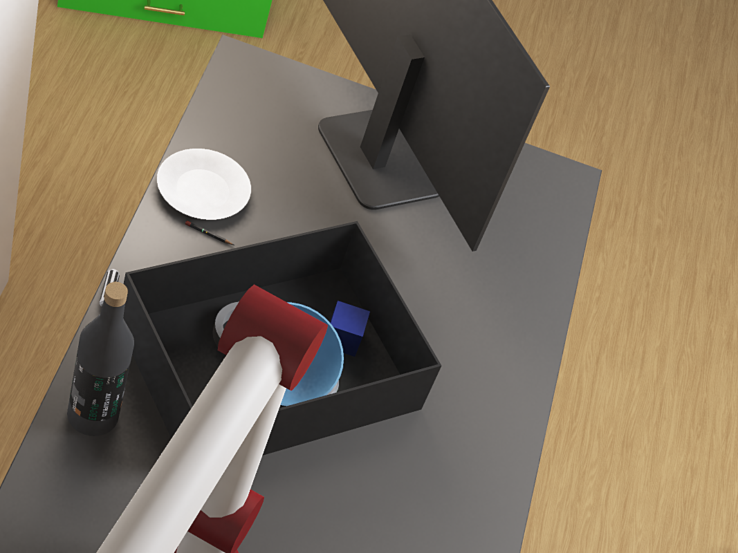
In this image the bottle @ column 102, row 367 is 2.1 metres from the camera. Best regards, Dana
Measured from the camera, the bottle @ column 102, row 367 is 2.1 metres away.
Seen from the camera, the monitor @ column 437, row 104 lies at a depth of 2.48 metres.
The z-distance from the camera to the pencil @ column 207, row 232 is 2.5 metres.
